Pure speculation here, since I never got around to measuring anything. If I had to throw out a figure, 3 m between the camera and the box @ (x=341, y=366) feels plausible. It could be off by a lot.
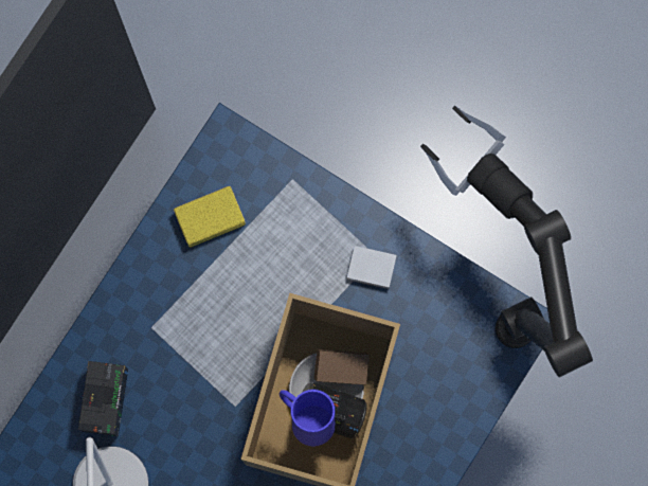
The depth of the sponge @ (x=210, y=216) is 3.88 m.
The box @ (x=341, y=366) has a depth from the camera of 3.8 m.
